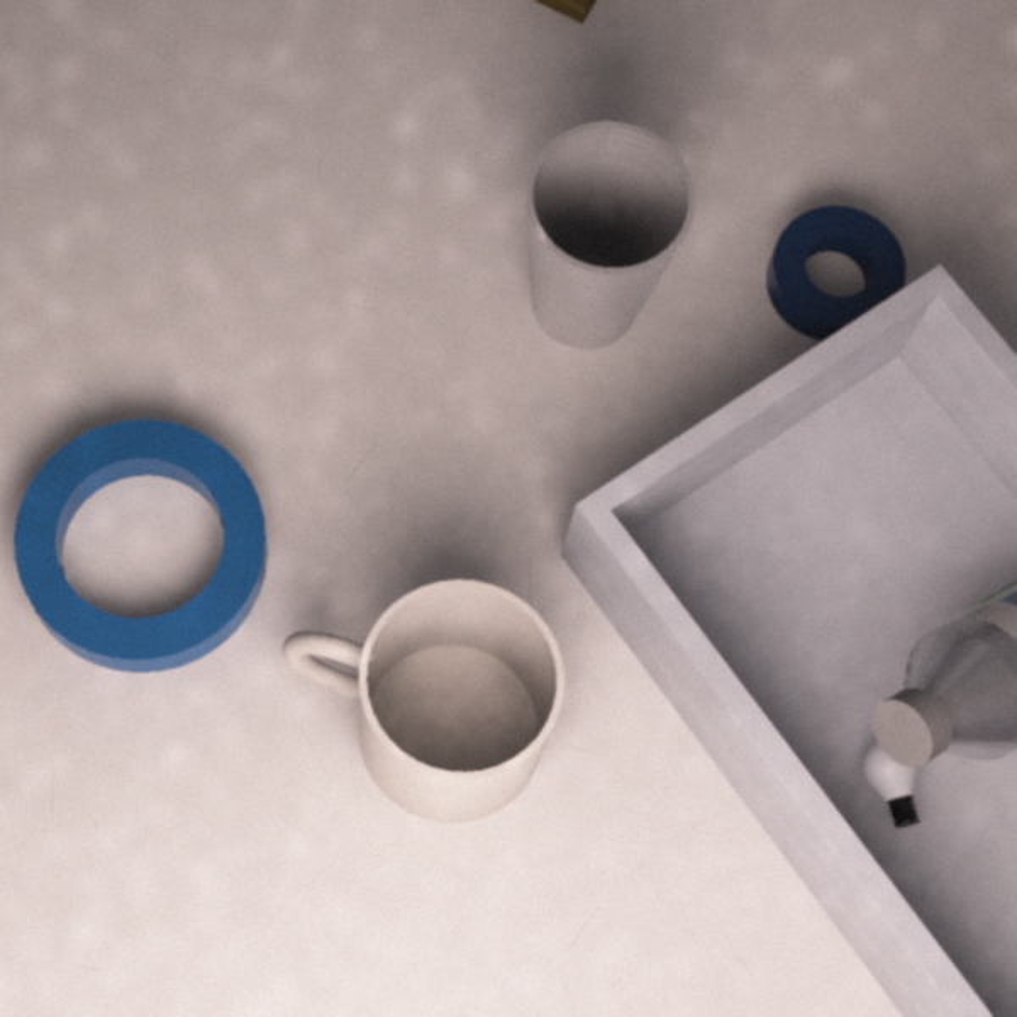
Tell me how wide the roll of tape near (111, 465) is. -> The width across the roll of tape near (111, 465) works out to 4.5 in.
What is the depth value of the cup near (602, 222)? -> The camera sees the cup near (602, 222) at a depth of 40 in.
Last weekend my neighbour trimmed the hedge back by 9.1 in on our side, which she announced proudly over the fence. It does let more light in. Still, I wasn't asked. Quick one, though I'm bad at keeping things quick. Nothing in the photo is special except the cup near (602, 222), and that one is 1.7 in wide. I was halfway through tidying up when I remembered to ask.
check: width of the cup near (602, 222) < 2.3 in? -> yes
